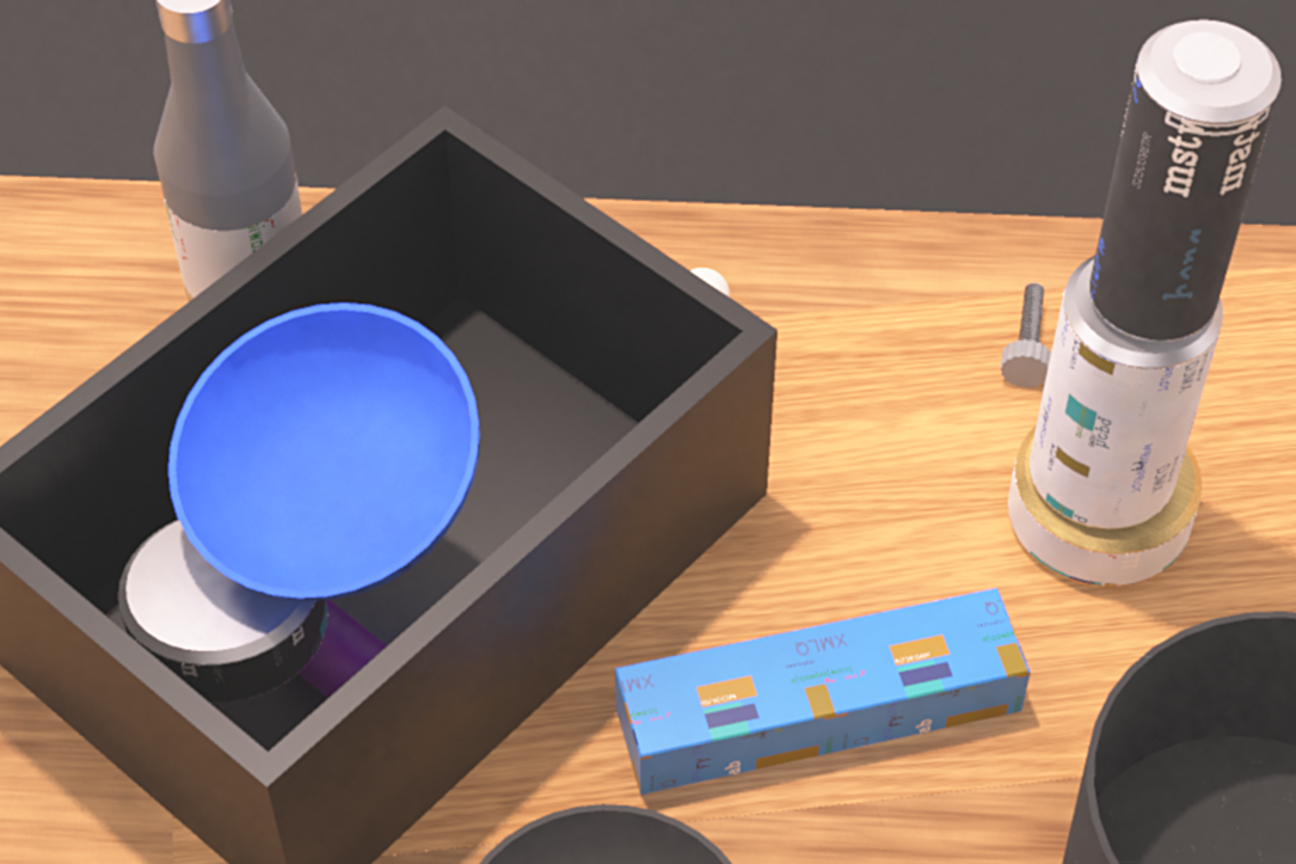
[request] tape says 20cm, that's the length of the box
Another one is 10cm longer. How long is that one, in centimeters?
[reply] That comes to 30cm.
